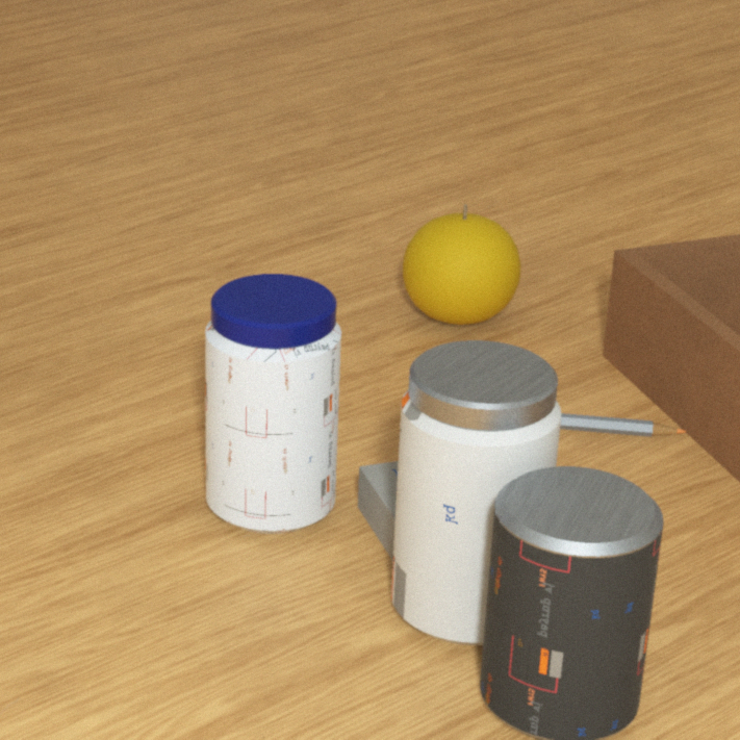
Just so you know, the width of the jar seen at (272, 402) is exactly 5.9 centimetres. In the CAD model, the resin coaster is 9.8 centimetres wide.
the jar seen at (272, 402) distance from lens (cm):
80.2
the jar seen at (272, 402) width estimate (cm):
5.9
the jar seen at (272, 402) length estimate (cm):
11.9
